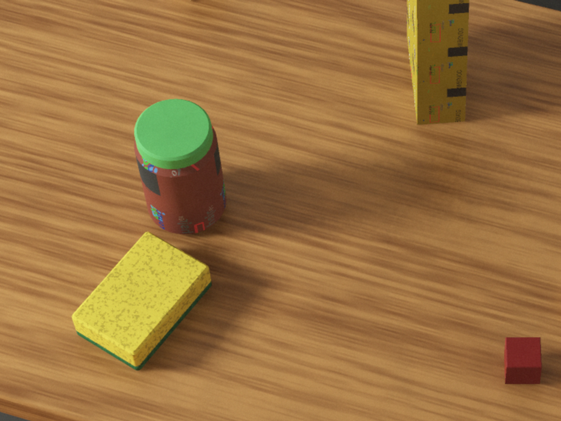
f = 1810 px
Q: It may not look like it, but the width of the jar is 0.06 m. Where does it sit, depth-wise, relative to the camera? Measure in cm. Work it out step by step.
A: True size = 6.0 cm, as given
Endpoints: (140, 174), (219, 158)
Size in the image = √((219 - 140)² + (174 - 158)²) = 81 px
Distance from the camera = focal length × true size / size in the image = 1810 × 6.0 / 81 = 134.1 cm
